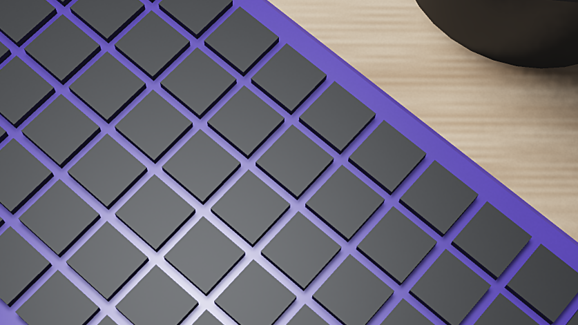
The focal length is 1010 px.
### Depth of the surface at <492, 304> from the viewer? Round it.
About 11 inches from the camera.

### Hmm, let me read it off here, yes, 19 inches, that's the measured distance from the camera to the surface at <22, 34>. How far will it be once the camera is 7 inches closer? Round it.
It works out to 12 inches.

